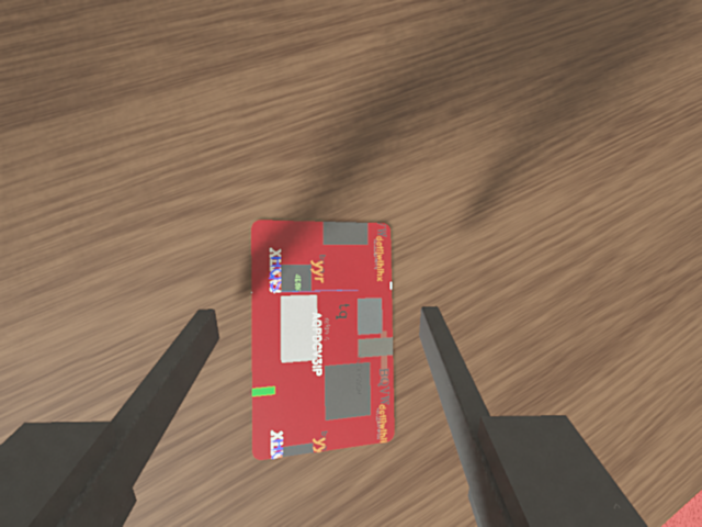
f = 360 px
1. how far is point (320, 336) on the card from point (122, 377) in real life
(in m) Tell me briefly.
It's about 0.067 m.
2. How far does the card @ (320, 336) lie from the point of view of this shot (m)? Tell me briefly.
Estimated at 0.137 m.
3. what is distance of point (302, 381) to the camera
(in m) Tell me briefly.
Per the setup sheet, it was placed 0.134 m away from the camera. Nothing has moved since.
The camera is 0.134 m from point (302, 381).
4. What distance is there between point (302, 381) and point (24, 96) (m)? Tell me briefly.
0.131 m
